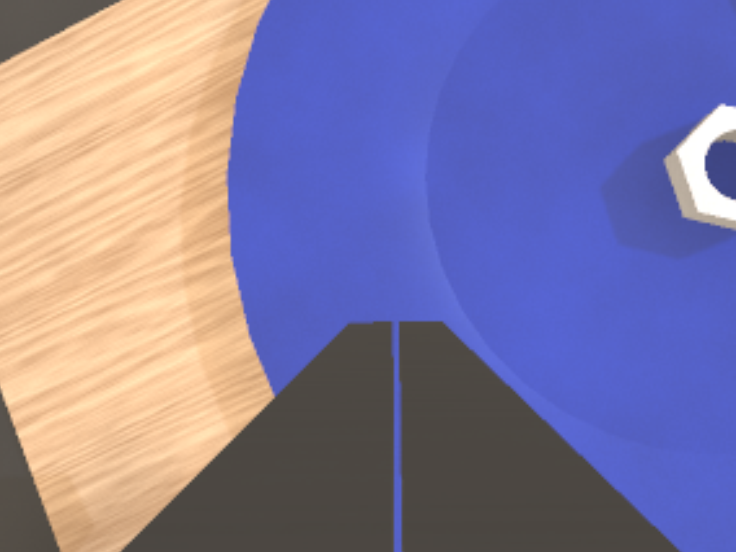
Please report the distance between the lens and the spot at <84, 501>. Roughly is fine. 22 centimeters
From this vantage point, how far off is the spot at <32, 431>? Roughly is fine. 22 centimeters
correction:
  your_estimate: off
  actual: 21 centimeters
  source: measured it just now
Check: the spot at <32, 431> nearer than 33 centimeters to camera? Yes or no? yes
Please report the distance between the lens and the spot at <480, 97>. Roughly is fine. 19 centimeters
